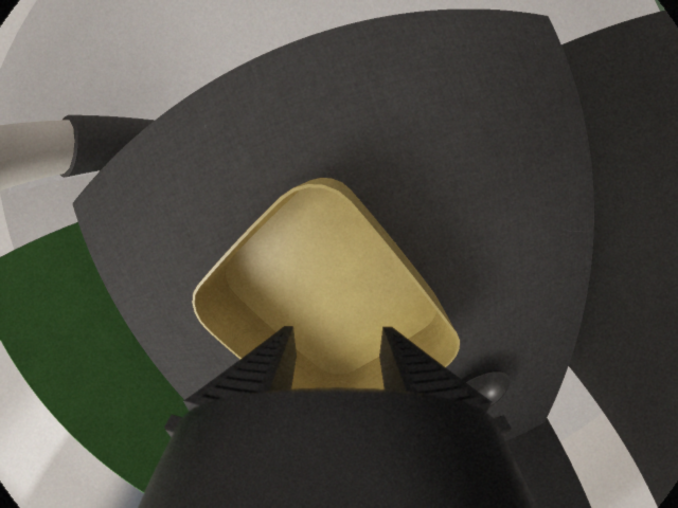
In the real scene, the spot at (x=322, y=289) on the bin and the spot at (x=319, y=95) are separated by 17.8 cm, point to point.
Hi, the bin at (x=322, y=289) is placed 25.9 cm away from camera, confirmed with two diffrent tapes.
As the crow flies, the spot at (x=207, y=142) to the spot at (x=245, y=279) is 15 cm.
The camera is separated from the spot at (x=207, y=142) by 21.2 cm.
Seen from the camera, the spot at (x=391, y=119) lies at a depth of 20.1 cm.
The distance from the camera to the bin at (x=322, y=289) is 25.9 cm.
